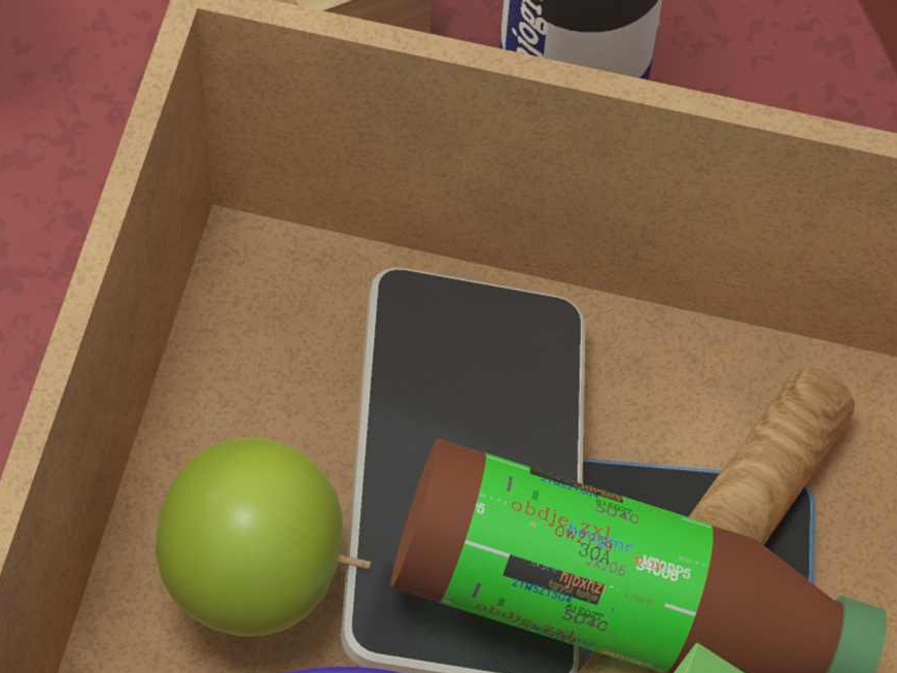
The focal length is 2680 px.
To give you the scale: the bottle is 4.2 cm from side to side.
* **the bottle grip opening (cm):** 4.2
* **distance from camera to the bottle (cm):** 71.8
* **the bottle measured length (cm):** 13.5
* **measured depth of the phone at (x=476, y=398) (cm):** 80.5
